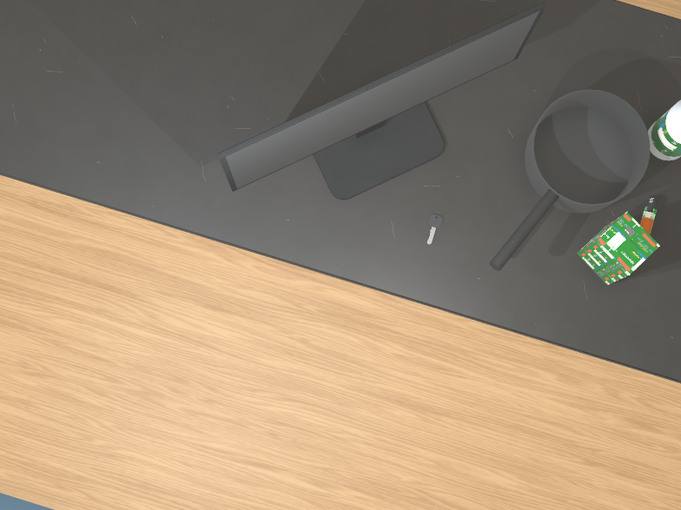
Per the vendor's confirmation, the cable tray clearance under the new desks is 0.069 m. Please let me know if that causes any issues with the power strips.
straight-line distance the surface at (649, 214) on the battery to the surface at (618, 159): 0.11 m
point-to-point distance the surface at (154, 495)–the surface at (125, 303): 0.43 m
